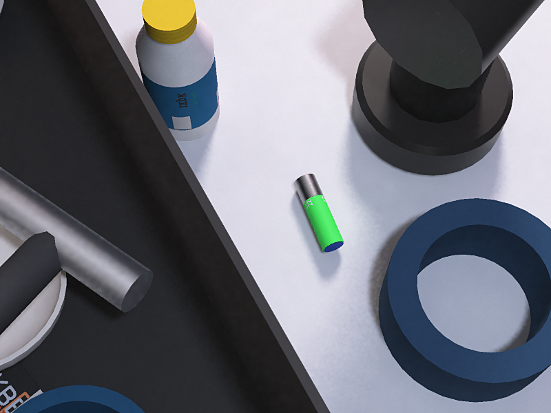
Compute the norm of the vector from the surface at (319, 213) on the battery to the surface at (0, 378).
213 millimeters
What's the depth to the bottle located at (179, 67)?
533 millimeters
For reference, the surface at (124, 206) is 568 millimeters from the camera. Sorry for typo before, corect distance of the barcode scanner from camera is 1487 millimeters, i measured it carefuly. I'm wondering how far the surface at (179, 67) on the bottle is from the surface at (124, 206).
101 millimeters
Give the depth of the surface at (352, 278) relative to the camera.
552 millimeters
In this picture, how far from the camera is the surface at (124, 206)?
568 millimeters
